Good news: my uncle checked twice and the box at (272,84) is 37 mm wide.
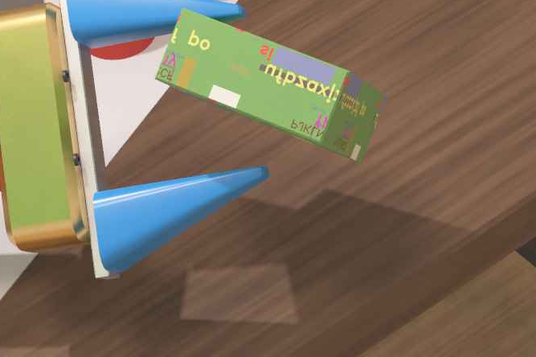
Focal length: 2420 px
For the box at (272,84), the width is 37 mm.
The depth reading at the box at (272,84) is 1116 mm.
